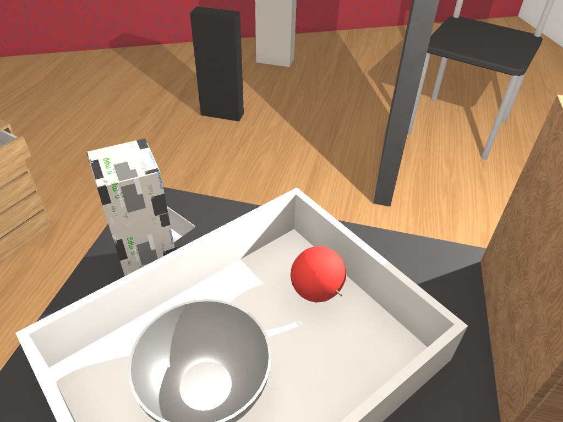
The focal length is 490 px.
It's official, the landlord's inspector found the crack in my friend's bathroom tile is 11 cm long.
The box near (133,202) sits 56.2 cm from the camera.
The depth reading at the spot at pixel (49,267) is 178.3 cm.
